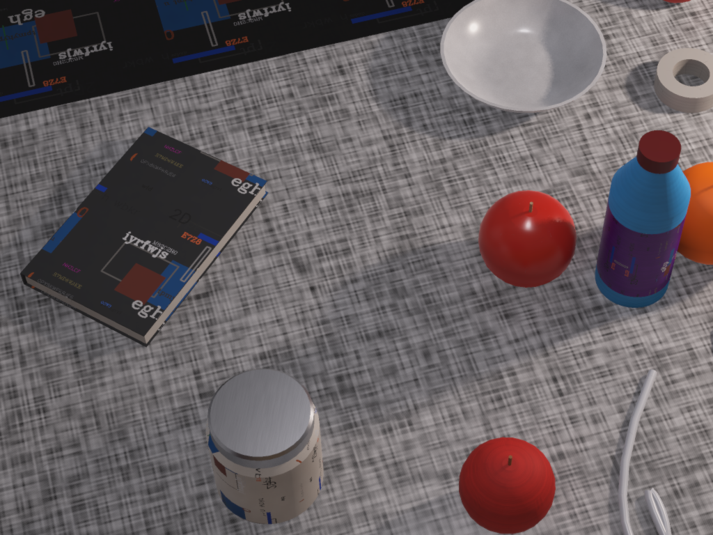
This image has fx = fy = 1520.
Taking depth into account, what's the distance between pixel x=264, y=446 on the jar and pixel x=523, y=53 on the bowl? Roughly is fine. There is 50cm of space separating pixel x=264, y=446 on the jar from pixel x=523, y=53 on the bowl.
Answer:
50cm
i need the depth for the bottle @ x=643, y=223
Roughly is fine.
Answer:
111cm
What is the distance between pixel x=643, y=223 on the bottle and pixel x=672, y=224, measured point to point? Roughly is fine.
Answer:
2cm
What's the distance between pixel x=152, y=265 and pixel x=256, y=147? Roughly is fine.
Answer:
16cm
